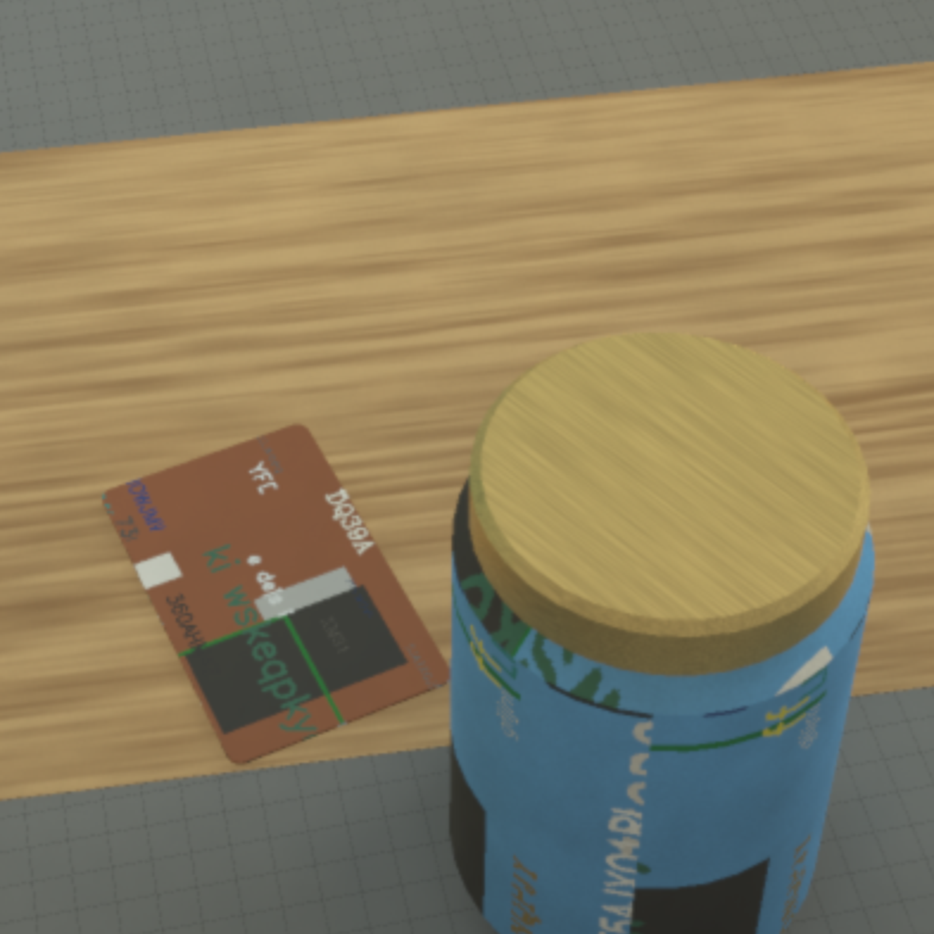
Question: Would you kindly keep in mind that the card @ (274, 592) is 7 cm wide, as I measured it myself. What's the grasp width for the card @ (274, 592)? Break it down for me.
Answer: True size ≈ 7.0 cm (given)
So the width is 7.0 cm.
